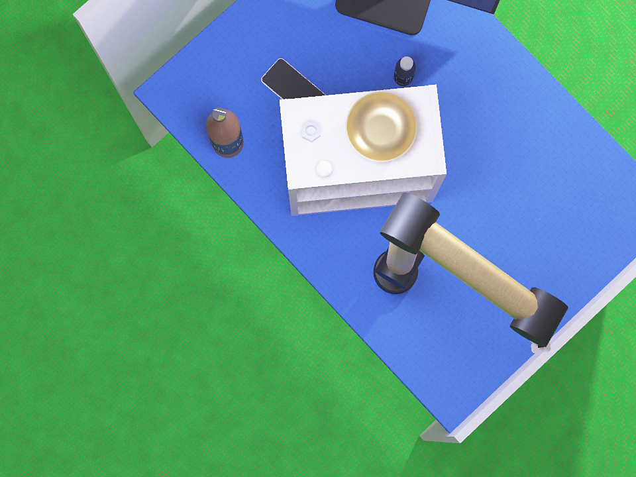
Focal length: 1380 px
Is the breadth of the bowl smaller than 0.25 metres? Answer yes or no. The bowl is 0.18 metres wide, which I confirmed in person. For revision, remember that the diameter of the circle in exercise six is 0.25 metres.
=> yes
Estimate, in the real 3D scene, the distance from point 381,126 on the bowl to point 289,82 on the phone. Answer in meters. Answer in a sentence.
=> From point 381,126 on the bowl to point 289,82 on the phone it is 0.55 metres.
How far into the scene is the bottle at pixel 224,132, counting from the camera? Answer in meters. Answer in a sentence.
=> The z-distance from the camera to the bottle at pixel 224,132 is 3.73 metres.
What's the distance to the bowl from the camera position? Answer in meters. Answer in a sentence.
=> The depth of the bowl is 3.54 metres.
